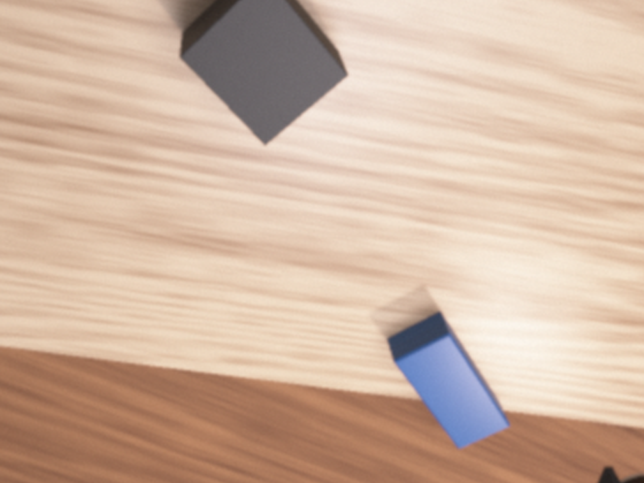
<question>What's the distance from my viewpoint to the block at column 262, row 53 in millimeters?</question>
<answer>Around 276 millimeters.</answer>
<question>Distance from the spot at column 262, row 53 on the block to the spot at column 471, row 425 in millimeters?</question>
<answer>The distance is about 237 millimeters.</answer>
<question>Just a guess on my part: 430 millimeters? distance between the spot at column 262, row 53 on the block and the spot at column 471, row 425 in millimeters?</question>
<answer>~237 millimeters</answer>
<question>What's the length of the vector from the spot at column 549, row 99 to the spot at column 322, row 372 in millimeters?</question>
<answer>My estimate is 176 millimeters.</answer>
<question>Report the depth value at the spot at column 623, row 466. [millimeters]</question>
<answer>Roughly 474 millimeters from the viewpoint.</answer>
